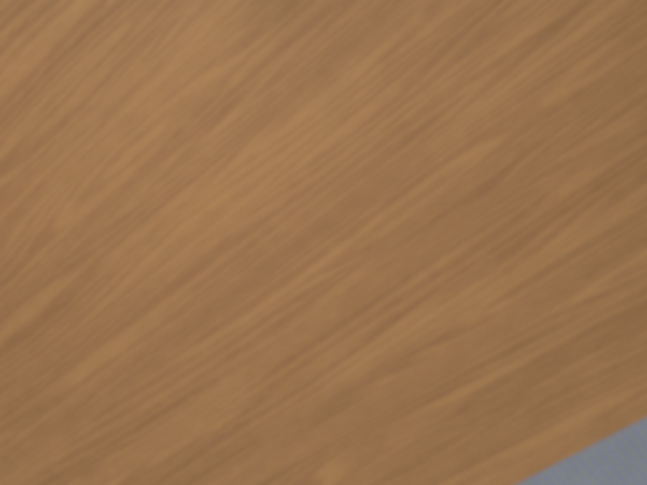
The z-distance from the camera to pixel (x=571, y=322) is 15 in.
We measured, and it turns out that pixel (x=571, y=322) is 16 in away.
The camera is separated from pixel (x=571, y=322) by 16 in.
